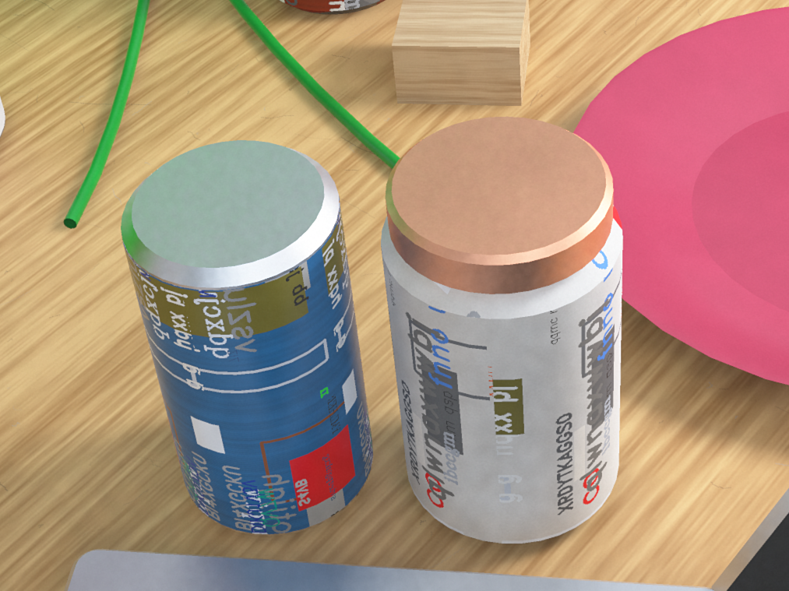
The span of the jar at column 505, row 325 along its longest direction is 138mm.
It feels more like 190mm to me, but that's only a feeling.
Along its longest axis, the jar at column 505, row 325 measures 138mm.
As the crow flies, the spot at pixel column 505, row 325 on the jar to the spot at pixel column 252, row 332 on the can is 74mm.
